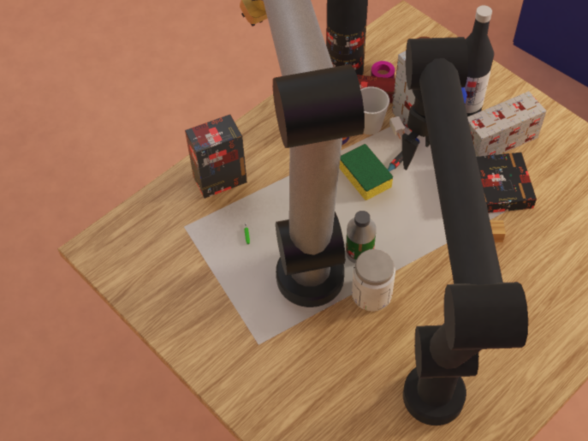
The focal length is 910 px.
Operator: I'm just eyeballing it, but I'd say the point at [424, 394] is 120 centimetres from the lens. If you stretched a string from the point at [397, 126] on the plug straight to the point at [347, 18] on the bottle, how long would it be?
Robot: The distance from the point at [397, 126] on the plug to the point at [347, 18] on the bottle is 26 centimetres.
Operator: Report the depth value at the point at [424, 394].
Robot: The point at [424, 394] sits 159 centimetres from the camera.
